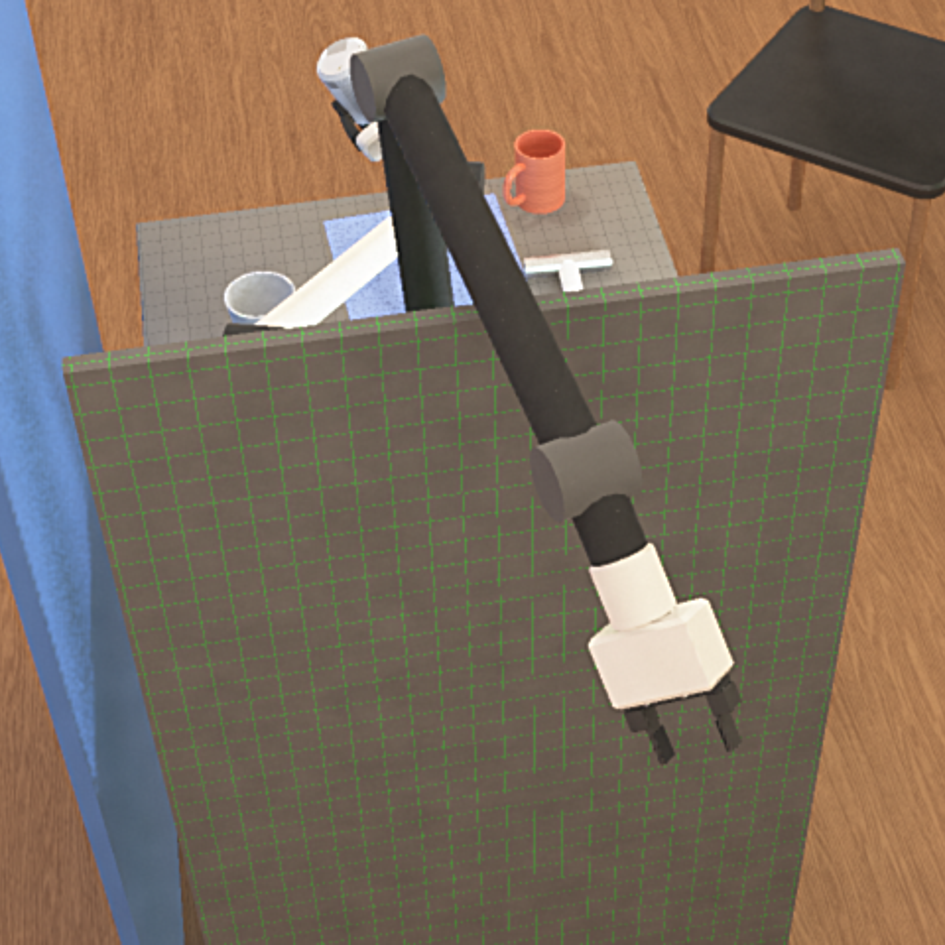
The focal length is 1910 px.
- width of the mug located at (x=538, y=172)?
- 0.07 m.
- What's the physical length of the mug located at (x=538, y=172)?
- 0.11 m.
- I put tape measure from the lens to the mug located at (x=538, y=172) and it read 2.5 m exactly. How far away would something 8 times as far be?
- 20 m.
